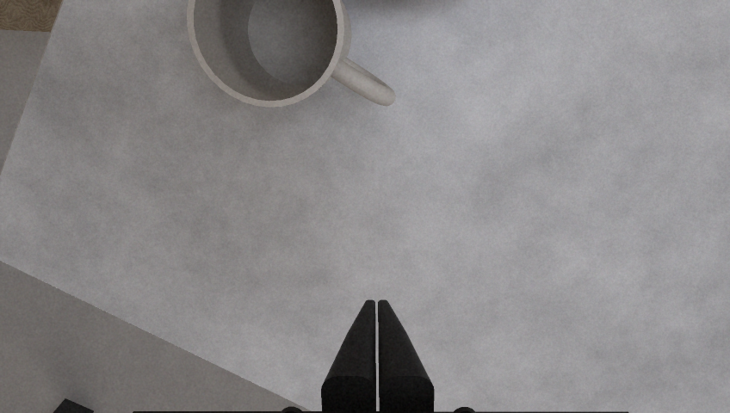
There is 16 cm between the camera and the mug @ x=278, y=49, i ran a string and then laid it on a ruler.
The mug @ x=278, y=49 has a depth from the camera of 16 cm.
